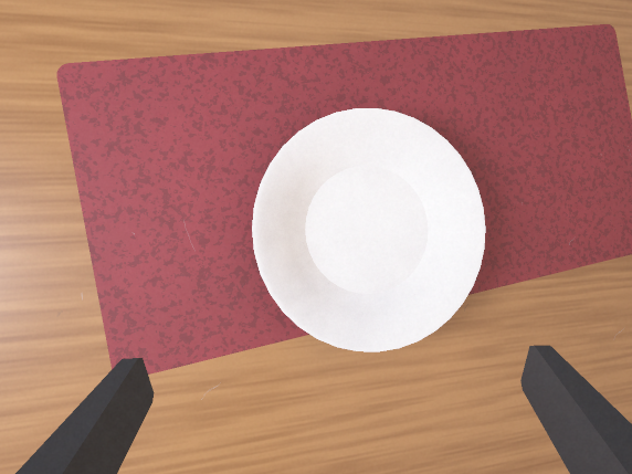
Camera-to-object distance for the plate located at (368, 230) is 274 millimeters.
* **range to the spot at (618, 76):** 317 millimeters
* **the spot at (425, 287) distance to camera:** 274 millimeters
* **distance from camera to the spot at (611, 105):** 316 millimeters
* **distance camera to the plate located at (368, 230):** 274 millimeters
